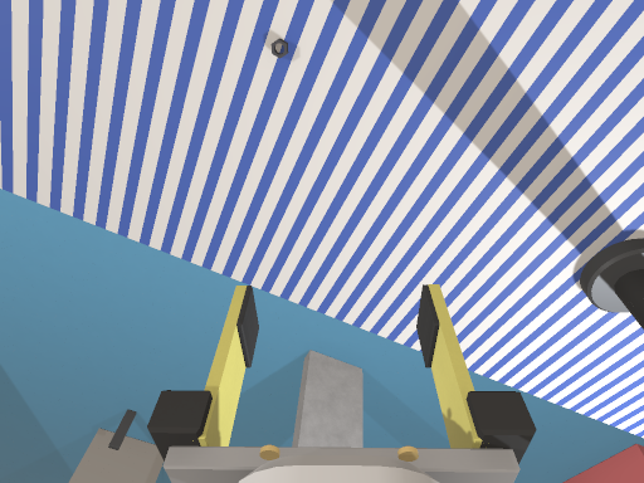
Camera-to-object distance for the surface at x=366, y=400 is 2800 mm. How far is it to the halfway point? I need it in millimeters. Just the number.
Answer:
1400
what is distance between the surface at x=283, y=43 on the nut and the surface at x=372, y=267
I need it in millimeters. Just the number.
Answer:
336
